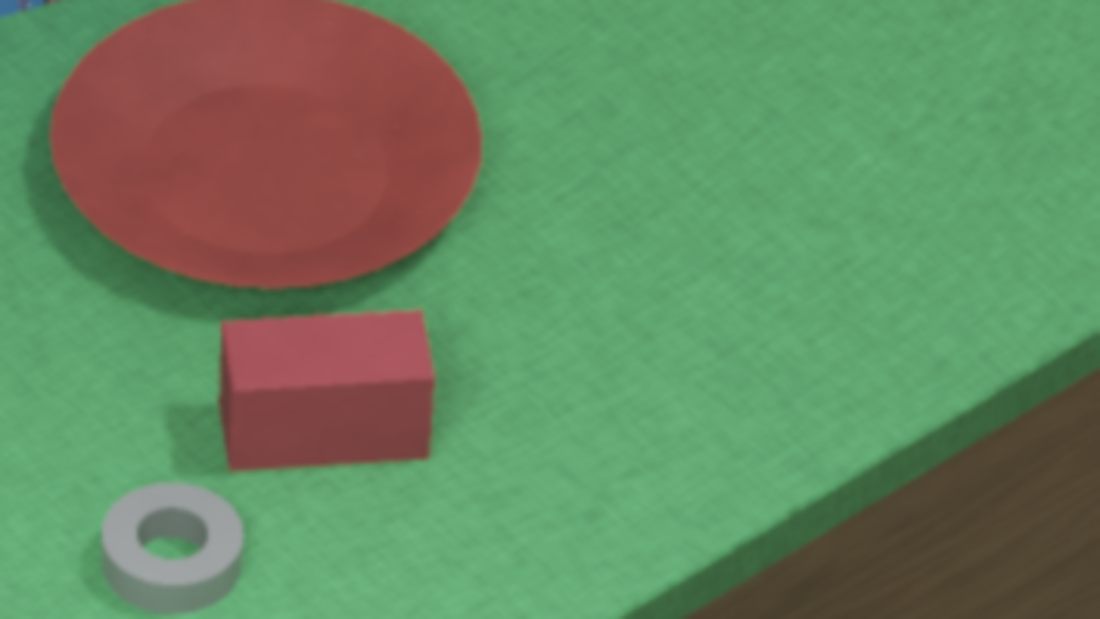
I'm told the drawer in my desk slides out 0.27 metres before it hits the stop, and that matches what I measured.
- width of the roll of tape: 0.06 metres
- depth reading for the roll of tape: 3.31 metres
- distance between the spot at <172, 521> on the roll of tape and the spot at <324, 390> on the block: 0.09 metres
